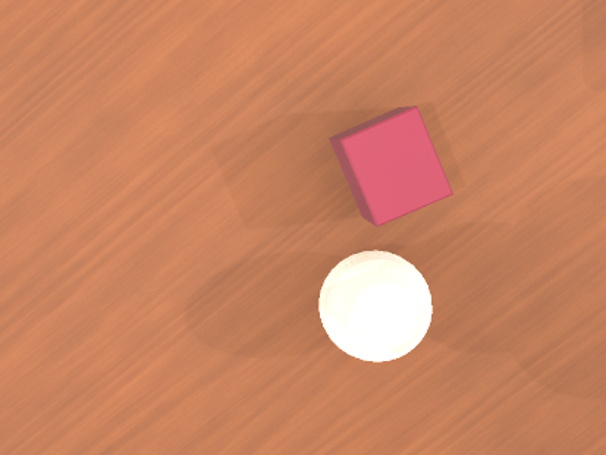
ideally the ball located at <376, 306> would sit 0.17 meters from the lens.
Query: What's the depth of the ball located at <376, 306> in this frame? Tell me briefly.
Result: Around 0.26 meters.
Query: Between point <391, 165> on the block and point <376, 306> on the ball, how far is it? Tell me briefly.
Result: Around 0.048 meters.
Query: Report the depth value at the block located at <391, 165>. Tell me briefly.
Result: About 0.264 meters from the camera.
